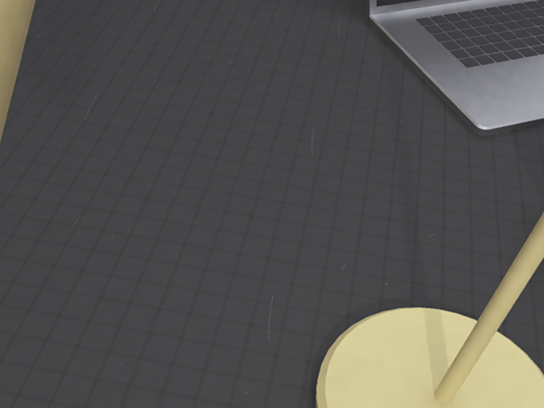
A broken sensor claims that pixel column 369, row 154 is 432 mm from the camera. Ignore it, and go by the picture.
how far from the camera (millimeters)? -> Around 685 mm.
